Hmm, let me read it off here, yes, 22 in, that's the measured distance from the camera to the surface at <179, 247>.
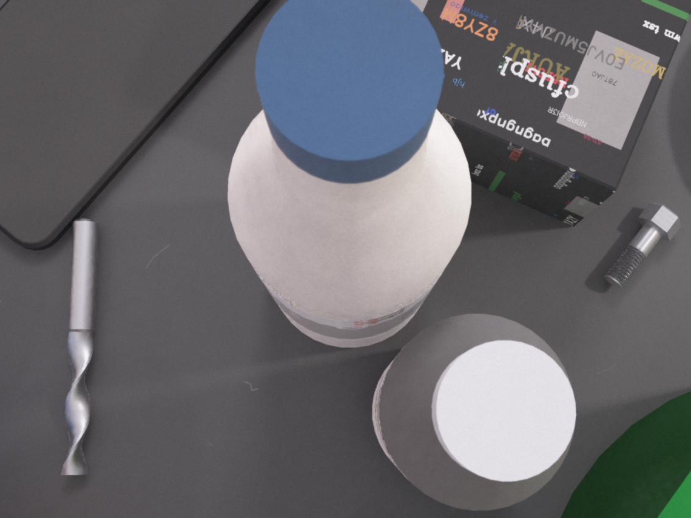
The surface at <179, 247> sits 22 in from the camera.
